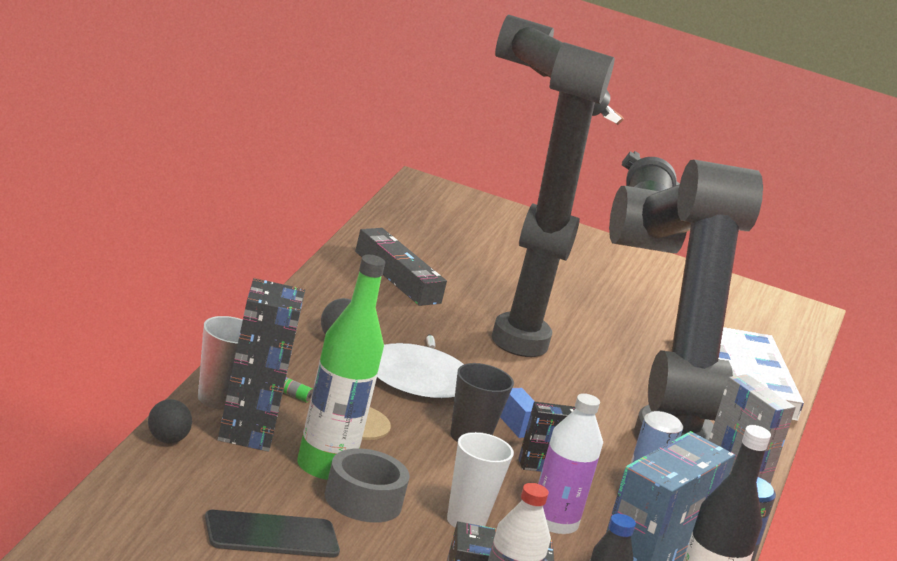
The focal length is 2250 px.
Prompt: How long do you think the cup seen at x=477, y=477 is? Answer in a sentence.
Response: The longest visible dimension of the cup seen at x=477, y=477 is 0.12 m.

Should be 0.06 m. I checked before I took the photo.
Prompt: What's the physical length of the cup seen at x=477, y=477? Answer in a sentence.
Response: The true length of the cup seen at x=477, y=477, not its pixel size, is 0.06 m.

